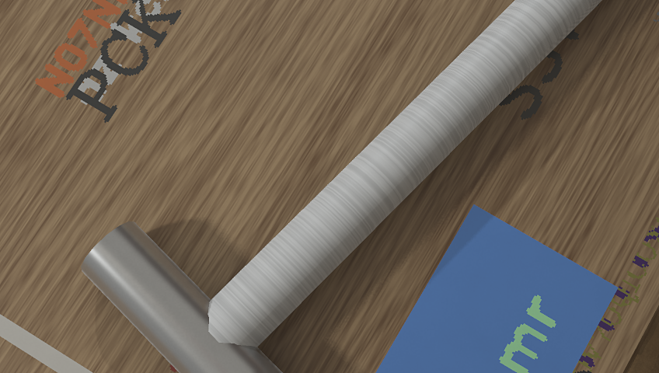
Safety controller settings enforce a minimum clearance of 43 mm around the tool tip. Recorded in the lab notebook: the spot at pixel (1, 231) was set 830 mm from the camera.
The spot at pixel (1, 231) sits 830 mm from the camera.
